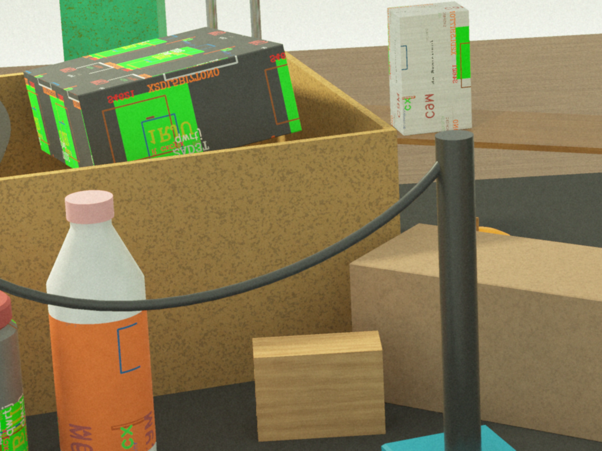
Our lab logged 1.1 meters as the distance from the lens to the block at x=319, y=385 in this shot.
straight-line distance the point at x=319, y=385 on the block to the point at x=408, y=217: 0.4 meters
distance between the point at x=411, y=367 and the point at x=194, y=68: 0.2 meters
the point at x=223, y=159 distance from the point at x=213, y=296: 0.2 meters
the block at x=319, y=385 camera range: 1.1 meters
